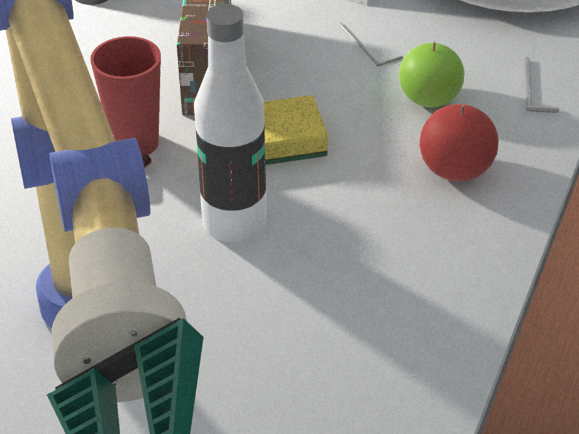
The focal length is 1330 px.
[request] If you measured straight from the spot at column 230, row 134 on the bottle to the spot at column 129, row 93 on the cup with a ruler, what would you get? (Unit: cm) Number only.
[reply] 15.4
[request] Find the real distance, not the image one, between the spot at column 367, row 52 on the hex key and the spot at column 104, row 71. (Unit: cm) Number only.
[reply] 30.2
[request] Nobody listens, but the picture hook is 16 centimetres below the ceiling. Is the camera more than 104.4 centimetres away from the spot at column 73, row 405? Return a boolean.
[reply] False
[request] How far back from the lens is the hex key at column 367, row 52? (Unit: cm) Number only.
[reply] 142.4
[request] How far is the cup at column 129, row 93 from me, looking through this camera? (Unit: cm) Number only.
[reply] 124
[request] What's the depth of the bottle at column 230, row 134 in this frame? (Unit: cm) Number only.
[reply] 113
